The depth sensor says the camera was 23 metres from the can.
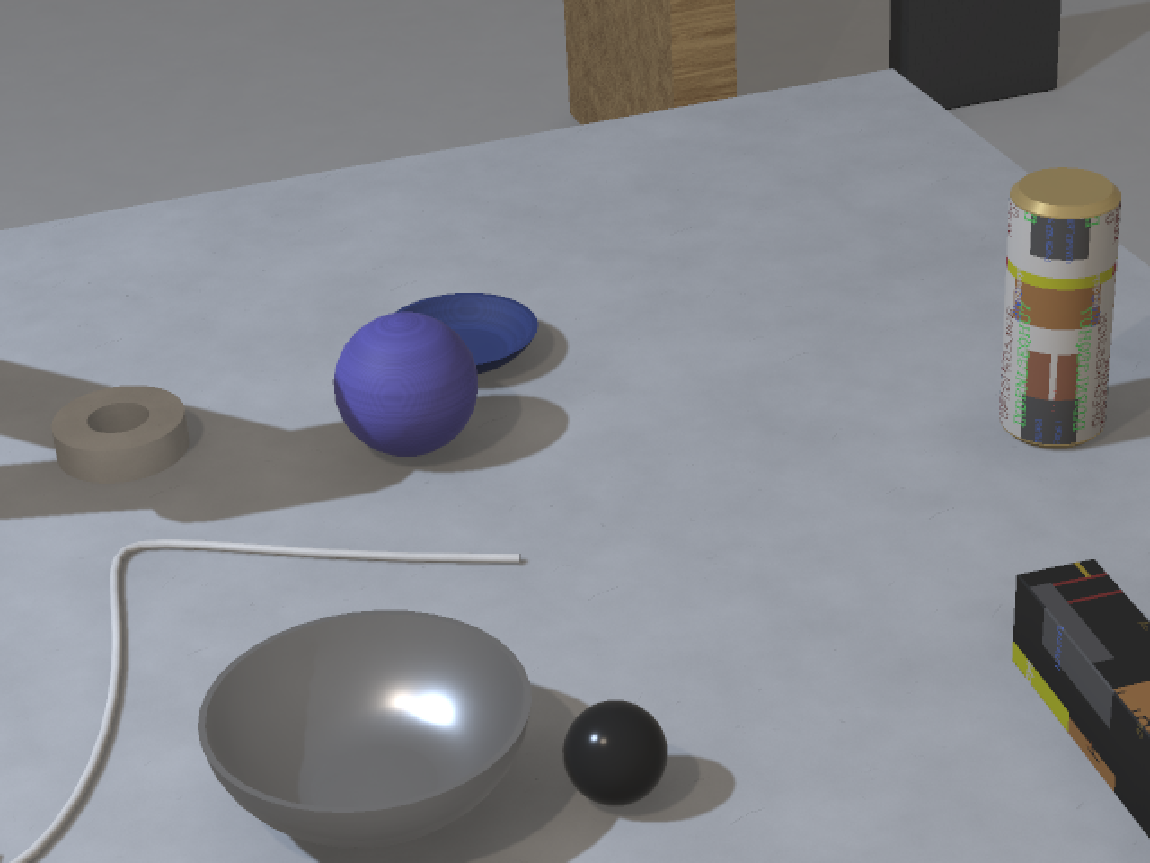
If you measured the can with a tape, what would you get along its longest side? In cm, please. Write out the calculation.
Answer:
23 metres can't be right, so I'll go by the picture.
Depth: about 117.2 cm
Endpoints: (1053, 448), (1066, 168)
Apparent size = sqrt((1066 - 1053)^2 + (448 - 168)^2) = 280 px
Focal length: about 2370 px
Real size = depth * apparent size / focal length = 117.2 * 280 / 2370 = 13.8 cm
